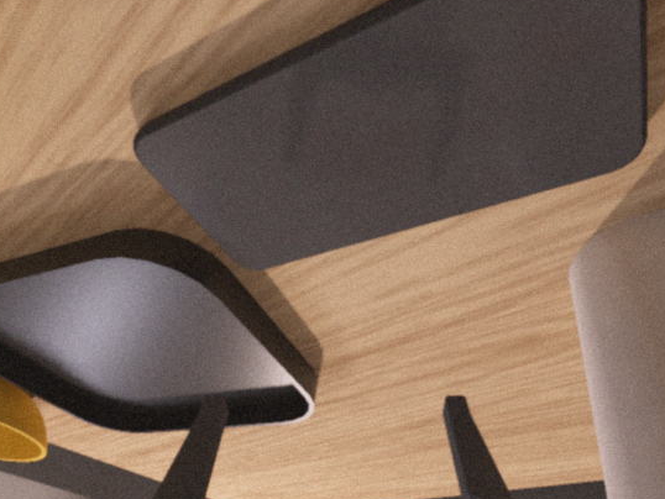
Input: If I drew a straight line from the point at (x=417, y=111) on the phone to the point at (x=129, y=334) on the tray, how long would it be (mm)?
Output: 202
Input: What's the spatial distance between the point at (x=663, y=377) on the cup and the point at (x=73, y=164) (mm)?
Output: 202
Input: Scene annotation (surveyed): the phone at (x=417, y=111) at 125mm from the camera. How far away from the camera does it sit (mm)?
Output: 125
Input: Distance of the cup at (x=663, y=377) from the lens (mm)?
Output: 114
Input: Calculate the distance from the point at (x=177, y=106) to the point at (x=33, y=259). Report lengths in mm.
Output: 116
